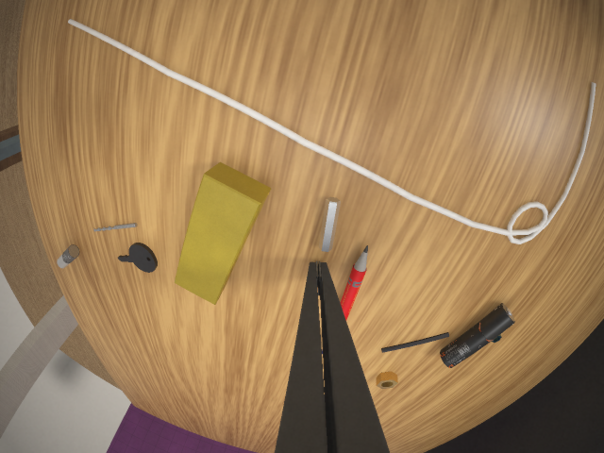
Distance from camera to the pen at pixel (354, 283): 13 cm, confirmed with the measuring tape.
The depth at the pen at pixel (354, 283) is 13 cm.
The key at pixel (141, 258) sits 15.1 cm from the camera.
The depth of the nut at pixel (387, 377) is 17.5 cm.
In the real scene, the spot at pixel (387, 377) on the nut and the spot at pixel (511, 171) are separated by 16.6 cm, point to point.
